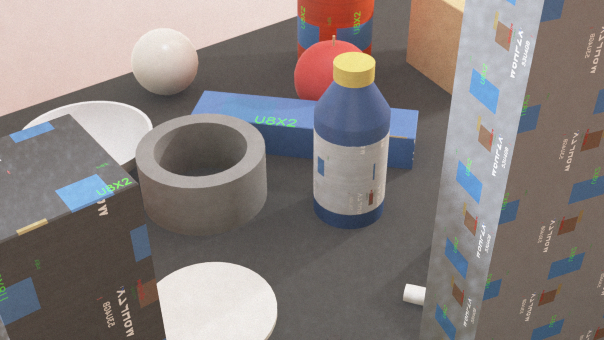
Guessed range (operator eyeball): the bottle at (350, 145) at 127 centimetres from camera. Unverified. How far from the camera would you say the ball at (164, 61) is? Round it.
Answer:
71 centimetres
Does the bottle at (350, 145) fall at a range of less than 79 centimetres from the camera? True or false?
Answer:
true
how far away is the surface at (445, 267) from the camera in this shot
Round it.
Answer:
42 centimetres
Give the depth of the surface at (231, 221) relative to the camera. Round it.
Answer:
58 centimetres
